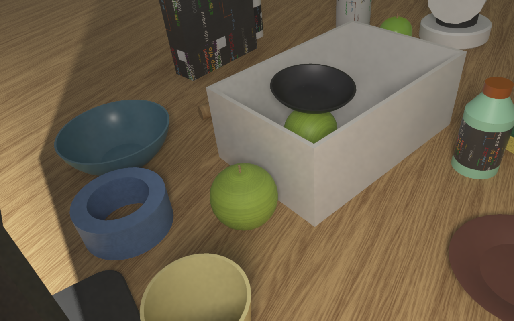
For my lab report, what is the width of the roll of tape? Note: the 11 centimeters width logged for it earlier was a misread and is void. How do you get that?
Distance from the camera ≈ 48.9 cm
Edge pixels: (80, 235), (166, 192)
Span in pixels = √((166 − 80)² + (235 − 192)²) = 96 px
Focal length ≈ 410 px
Actual span = distance from the camera × span in pixels / focal length = 48.9 × 96 / 410 = 11.4 cm
